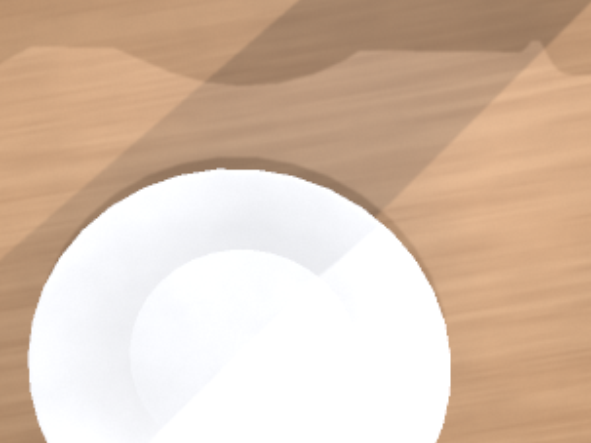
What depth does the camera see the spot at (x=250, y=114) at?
379 mm.

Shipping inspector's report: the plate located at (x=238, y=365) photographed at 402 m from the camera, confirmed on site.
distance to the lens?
I think there's been a mix-up: it looks like 402 mm, not 402 m.

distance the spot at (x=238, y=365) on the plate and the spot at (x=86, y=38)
133 mm.

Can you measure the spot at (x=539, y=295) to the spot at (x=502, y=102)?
75 mm.

